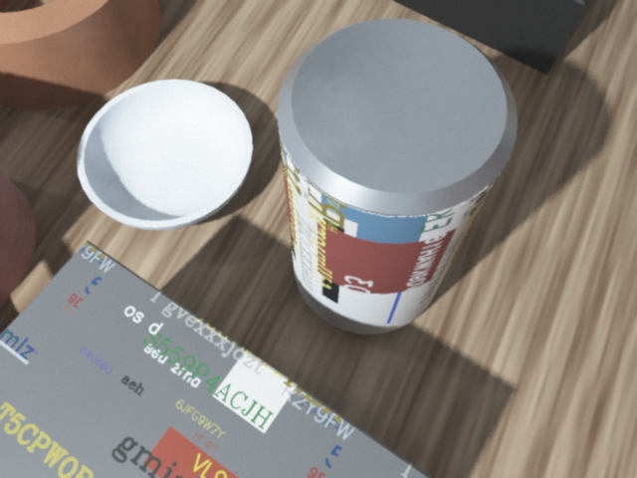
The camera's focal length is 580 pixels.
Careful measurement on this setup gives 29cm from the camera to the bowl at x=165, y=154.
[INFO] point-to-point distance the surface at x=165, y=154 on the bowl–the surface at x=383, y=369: 15cm
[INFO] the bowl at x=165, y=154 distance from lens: 29cm
